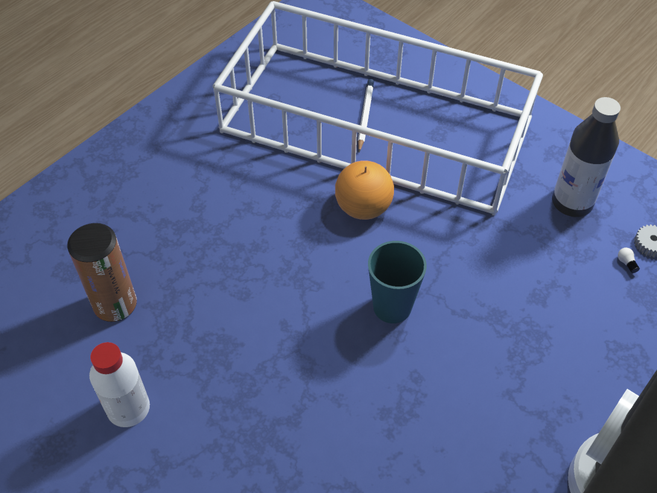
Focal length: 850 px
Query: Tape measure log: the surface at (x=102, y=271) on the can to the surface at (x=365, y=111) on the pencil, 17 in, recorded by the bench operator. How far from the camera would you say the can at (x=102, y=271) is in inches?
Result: 34.3 in.
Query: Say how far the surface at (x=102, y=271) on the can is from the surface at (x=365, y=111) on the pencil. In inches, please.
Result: 17 in.
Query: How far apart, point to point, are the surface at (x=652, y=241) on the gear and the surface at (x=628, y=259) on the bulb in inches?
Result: 1.8 in.
